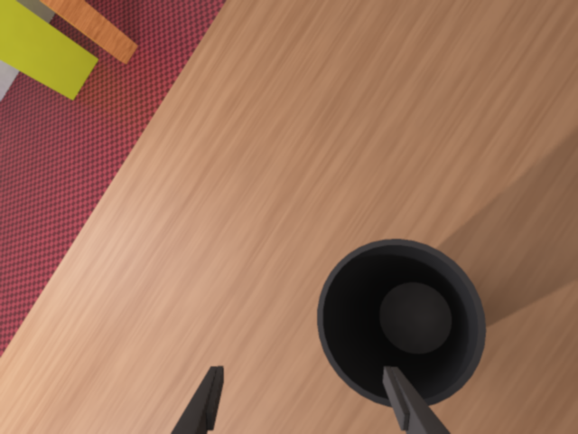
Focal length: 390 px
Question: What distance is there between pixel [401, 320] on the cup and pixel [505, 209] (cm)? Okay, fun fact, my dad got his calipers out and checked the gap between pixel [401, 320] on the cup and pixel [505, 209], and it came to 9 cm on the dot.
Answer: 9

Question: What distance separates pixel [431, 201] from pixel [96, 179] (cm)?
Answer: 128

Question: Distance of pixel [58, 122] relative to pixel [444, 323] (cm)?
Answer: 159

